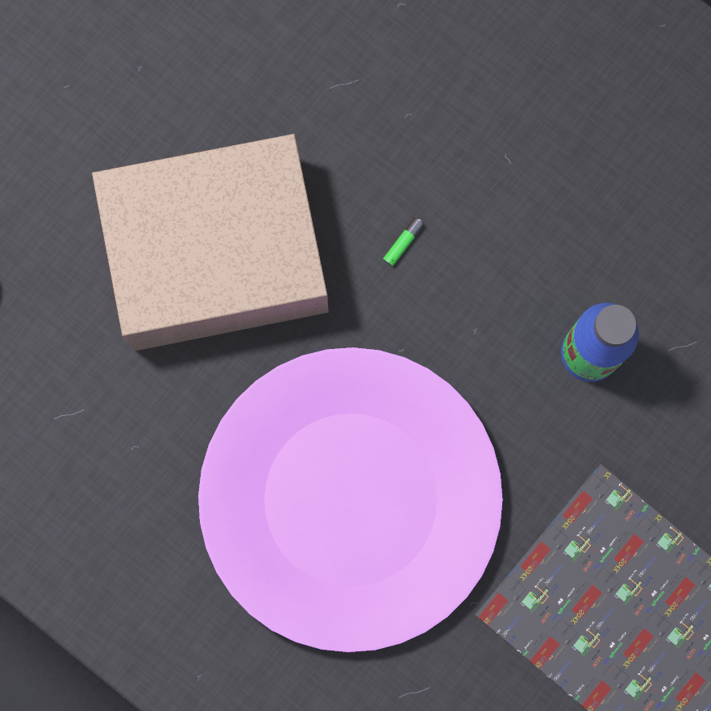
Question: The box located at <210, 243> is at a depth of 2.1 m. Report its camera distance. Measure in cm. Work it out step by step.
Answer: Distance = 210.0 cm (from the question)
Answer: 210.0 cm
